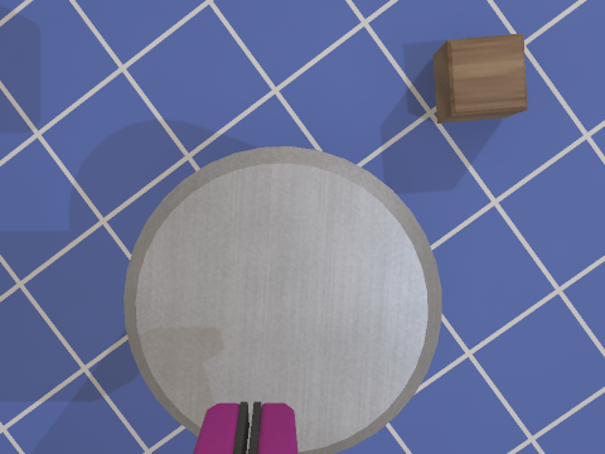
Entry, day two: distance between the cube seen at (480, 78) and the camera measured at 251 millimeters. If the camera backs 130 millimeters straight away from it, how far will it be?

381 millimeters

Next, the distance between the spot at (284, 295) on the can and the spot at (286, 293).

around 1 millimeter

